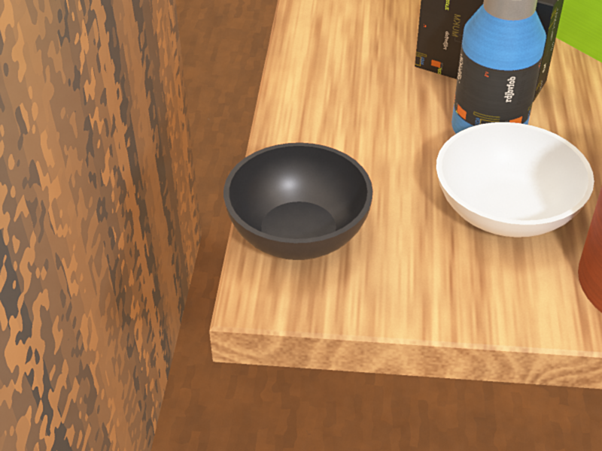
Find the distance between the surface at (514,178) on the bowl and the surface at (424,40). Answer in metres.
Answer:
About 0.128 m, straight-line.
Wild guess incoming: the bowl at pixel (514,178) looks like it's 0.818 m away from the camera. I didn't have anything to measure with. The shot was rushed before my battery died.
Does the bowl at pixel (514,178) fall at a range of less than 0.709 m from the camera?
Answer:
Yep
